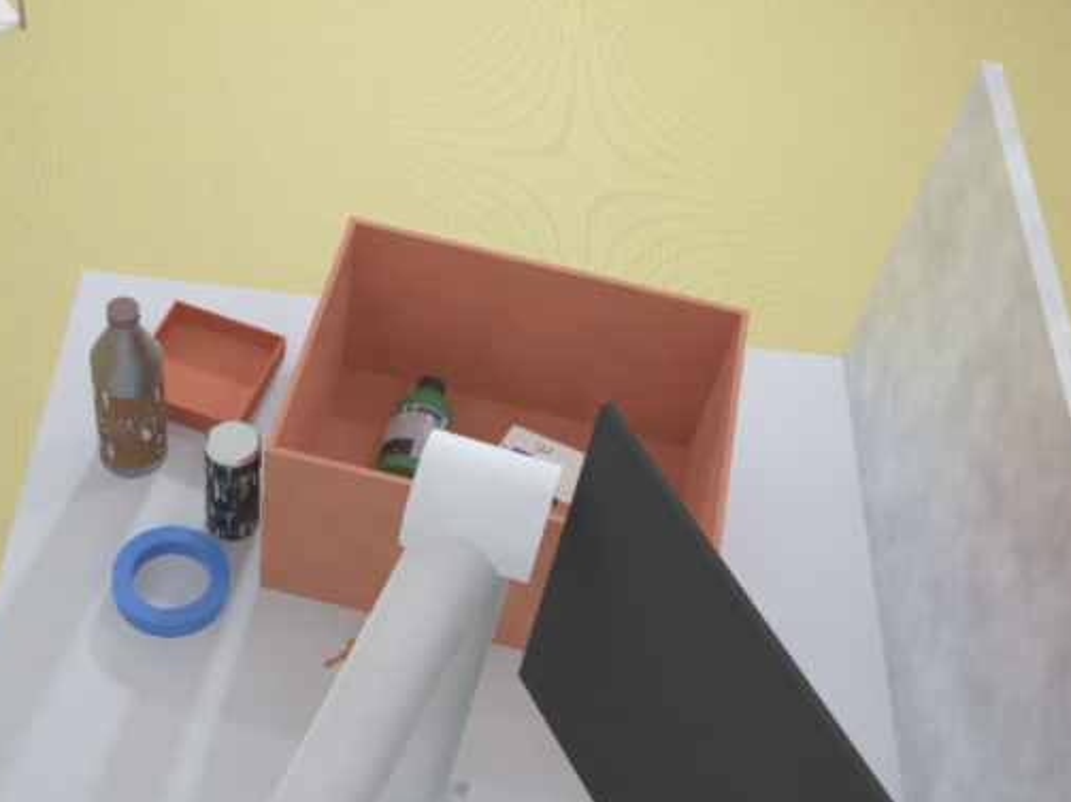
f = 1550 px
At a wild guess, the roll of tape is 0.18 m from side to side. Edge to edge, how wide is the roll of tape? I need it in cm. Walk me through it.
Distance ≈ 146.4 cm
Edge pixels: (111, 581), (228, 581)
Span in the image = 228 - 111 = 117 px
Actual span = distance * span in the image / focal length = 146.4 * 117 / 1550 = 11.1 cm
